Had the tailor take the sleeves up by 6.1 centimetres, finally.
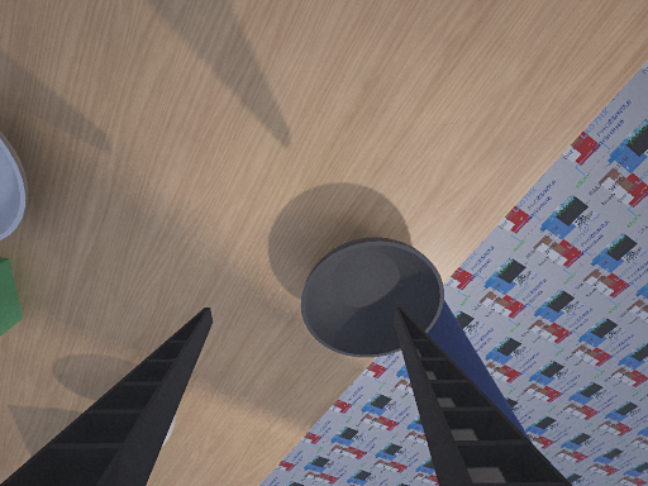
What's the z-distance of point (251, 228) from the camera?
24.3 centimetres.

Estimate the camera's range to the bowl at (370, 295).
27 centimetres.

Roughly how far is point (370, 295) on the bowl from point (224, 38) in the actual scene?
21.2 centimetres.

